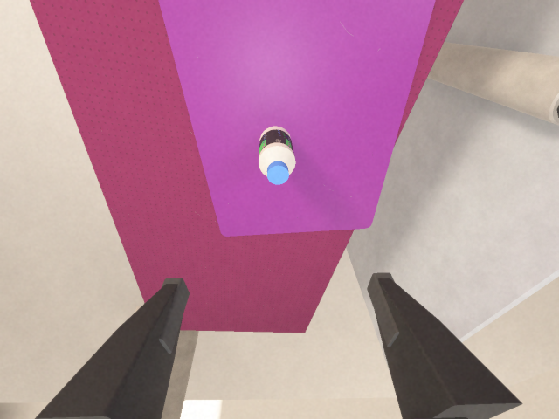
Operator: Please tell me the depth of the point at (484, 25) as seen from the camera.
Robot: 23.4 inches
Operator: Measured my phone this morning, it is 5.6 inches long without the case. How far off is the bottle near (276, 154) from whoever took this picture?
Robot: 12.9 inches
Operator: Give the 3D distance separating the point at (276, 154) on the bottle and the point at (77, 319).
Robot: 101 inches
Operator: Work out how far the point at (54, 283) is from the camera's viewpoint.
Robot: 65.2 inches
